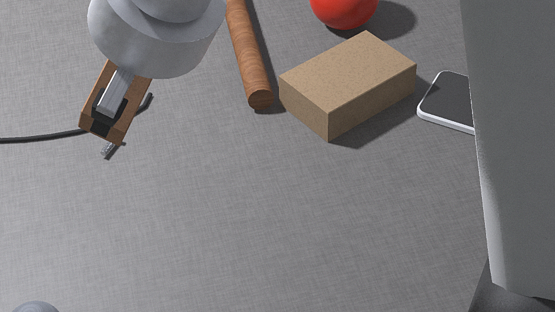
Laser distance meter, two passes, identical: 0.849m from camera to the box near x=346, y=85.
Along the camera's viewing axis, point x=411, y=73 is 0.872m out.
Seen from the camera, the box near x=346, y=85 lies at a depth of 0.849m.
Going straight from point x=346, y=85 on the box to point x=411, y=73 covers 0.066m.
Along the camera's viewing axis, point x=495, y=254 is 0.519m out.
